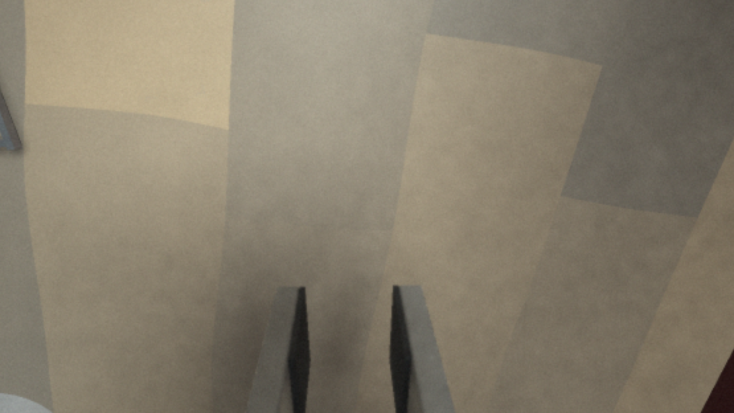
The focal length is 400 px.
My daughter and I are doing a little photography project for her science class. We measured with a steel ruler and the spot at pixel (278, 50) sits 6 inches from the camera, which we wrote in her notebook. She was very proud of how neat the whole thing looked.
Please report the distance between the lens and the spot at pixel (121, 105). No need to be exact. 6 inches.
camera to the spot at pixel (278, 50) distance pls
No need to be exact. 6 inches.
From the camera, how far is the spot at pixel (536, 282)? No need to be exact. 8 inches.
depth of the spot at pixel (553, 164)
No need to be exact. 7 inches.
